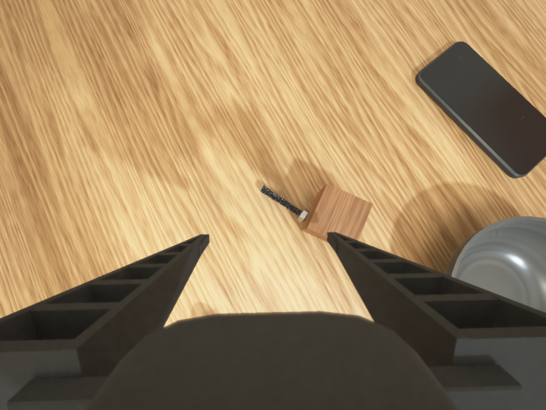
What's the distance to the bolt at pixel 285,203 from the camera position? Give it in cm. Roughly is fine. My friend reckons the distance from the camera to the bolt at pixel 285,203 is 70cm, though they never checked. 22cm
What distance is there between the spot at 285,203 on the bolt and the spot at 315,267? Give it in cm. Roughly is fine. 7cm
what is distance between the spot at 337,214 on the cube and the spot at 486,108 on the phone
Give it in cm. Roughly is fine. 21cm
